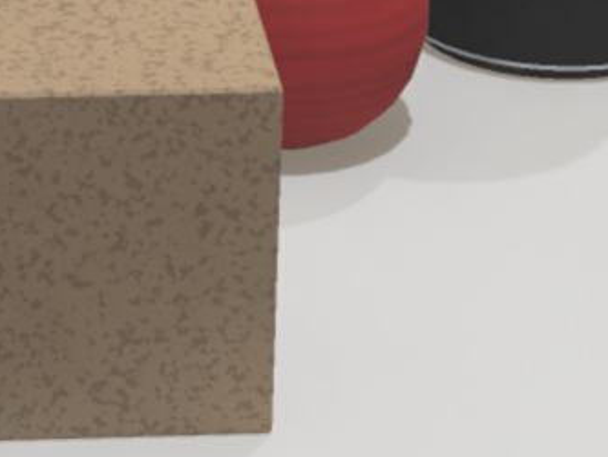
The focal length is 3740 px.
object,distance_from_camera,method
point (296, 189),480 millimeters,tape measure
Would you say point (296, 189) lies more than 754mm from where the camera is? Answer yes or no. No
